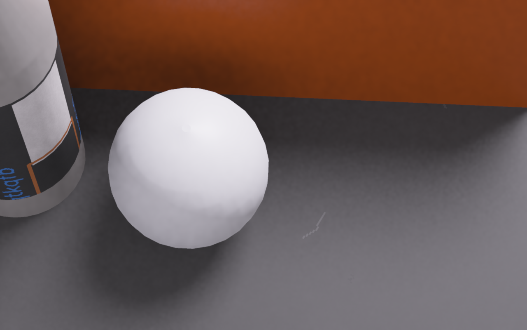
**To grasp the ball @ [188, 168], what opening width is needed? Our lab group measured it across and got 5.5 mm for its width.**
About 5.5 cm, going by the photo. Is 5.5 mm a typo?

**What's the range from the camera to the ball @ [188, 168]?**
33.2 cm

